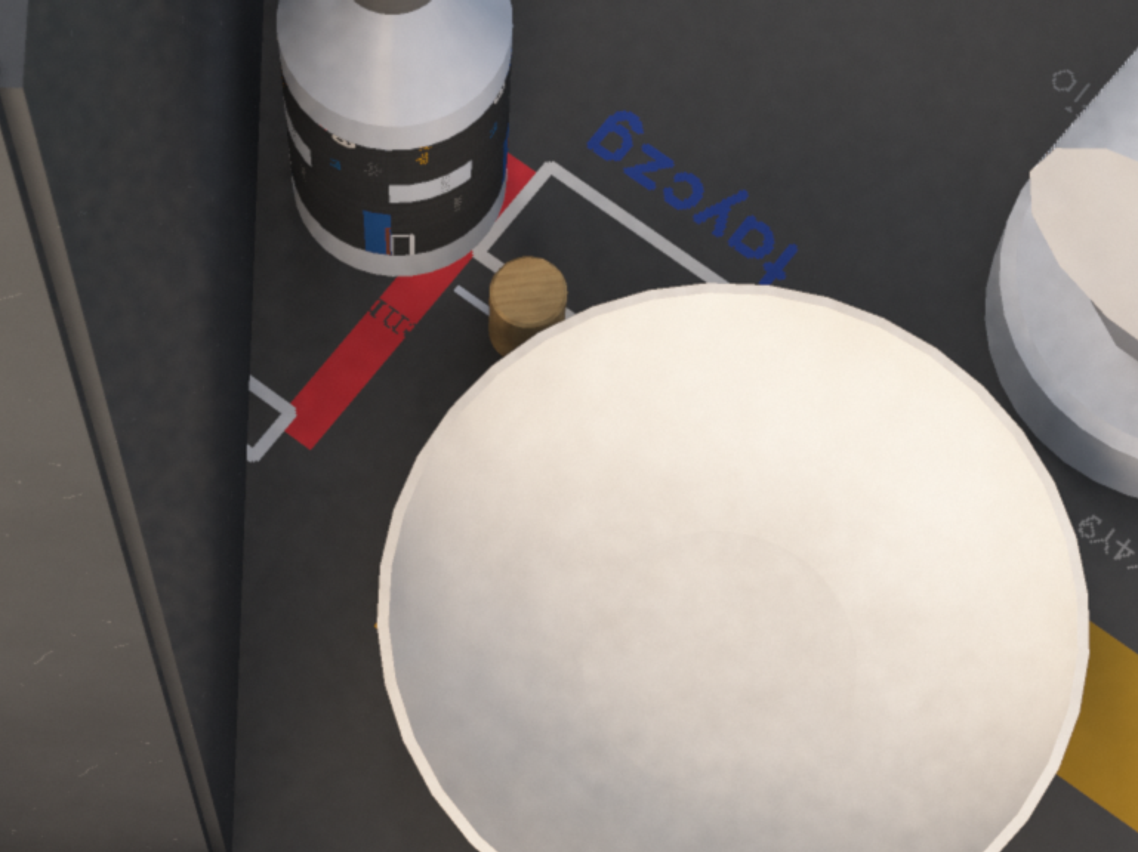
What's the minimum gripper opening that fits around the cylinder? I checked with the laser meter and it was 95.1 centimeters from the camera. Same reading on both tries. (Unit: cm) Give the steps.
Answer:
Distance from the camera ≈ 95.1 cm, as given
Edge pixels: (488, 320), (561, 275)
Size in pixels = √((561 - 488)² + (320 - 275)²) = 86 px
Focal length ≈ 3290 px
Physical size = distance from the camera · size in pixels / focal length = 95.1 · 86 / 3290 = 2.5 cm
